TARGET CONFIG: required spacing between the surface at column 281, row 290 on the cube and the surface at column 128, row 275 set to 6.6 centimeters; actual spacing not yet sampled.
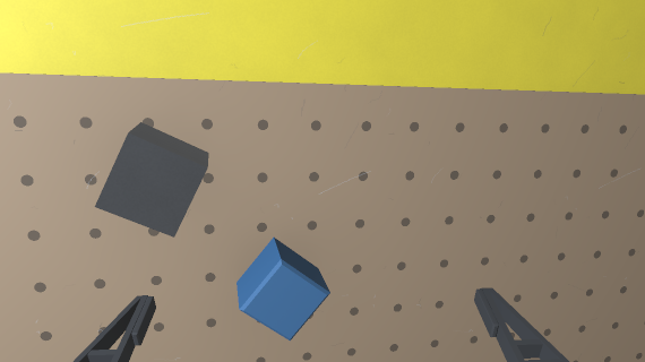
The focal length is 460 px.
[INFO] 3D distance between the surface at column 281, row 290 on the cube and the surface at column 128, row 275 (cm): 6.8
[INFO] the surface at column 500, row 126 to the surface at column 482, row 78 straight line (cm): 2.5
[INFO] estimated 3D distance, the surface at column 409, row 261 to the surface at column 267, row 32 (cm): 12.6
